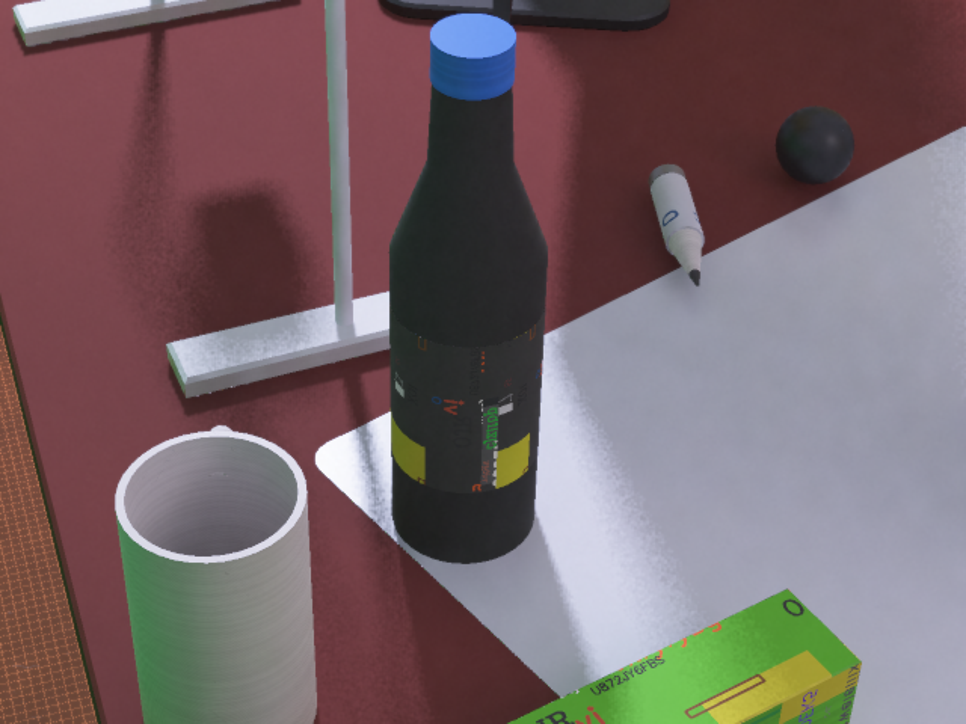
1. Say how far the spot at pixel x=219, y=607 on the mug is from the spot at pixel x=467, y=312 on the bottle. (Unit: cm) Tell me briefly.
It comes to 14.3 centimetres.
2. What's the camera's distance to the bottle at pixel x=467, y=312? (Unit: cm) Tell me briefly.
The depth is 74.5 centimetres.
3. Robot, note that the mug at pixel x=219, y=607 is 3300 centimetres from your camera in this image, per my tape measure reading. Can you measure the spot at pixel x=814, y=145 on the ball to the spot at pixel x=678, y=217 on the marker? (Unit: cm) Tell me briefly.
Estimated: 8.5 centimetres.
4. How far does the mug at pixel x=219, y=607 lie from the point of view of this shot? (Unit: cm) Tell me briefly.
3300 centimetres can't be right. It looks like about 68.8 centimetres.
